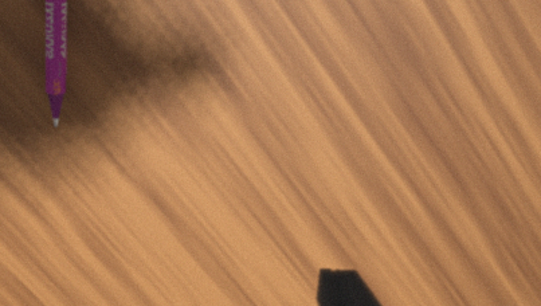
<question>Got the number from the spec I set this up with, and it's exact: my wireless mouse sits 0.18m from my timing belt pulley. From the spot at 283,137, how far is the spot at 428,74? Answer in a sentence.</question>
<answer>The straight-line distance between the spot at 283,137 and the spot at 428,74 is 0.06m.</answer>
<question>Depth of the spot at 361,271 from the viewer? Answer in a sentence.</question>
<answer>Seen from the camera, the spot at 361,271 lies at a depth of 0.32m.</answer>
